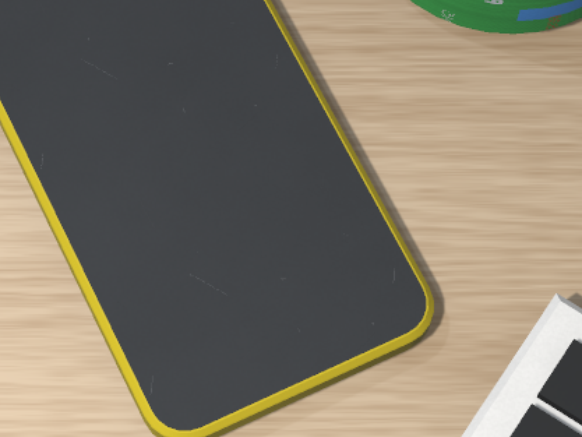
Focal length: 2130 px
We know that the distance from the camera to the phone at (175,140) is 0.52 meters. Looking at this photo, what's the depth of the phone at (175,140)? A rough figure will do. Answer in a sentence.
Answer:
The phone at (175,140) has a depth from the camera of 0.52 meters.
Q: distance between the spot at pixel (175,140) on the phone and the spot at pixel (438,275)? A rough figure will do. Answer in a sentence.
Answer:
The 3D distance between the spot at pixel (175,140) on the phone and the spot at pixel (438,275) comes to 0.07 meters.
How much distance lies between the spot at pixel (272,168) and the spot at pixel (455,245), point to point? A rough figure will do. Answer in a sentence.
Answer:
The direct distance between the spot at pixel (272,168) and the spot at pixel (455,245) works out to 0.05 meters.
